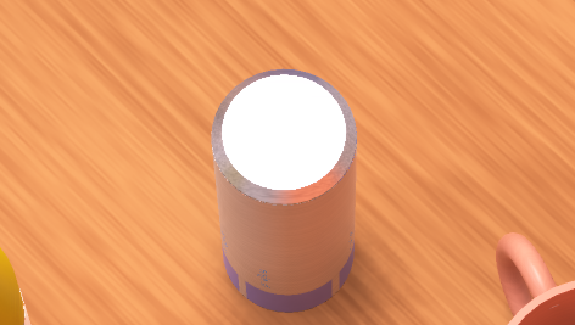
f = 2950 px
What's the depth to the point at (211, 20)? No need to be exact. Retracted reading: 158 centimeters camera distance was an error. About 123 centimeters.
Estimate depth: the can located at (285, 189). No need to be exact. About 106 centimeters.
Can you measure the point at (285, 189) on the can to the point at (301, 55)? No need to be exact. About 17 centimeters.
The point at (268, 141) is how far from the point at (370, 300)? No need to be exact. About 14 centimeters.
